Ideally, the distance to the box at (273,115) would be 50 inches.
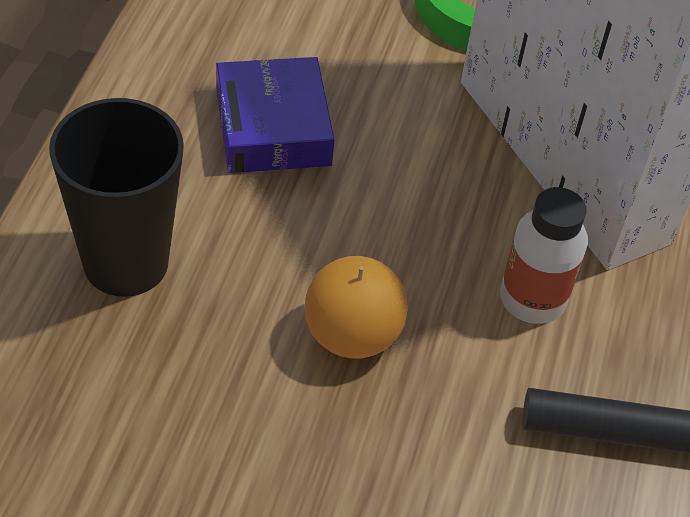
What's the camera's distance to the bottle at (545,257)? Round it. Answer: 33 inches
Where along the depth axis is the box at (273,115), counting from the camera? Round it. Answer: 37 inches
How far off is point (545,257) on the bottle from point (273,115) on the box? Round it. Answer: 8 inches
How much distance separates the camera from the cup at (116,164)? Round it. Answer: 34 inches
